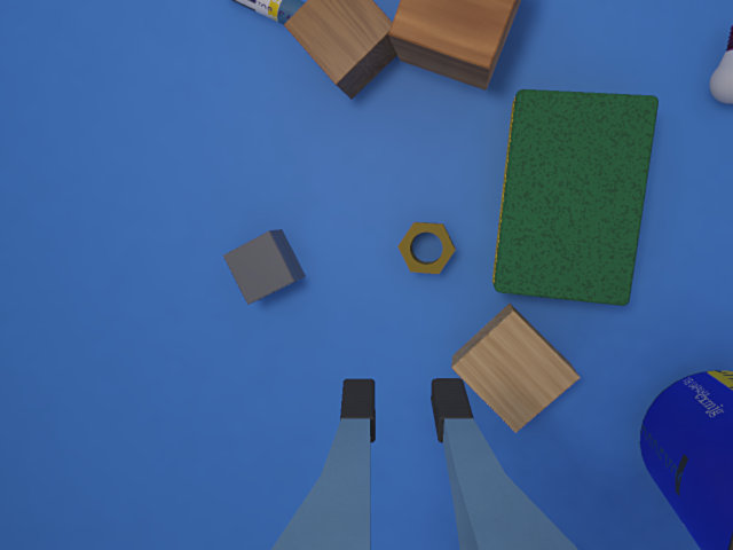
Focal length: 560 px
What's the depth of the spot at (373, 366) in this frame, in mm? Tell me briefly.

The depth is 316 mm.

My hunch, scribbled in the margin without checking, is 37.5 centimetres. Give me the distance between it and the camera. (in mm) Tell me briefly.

The depth is 316 mm.

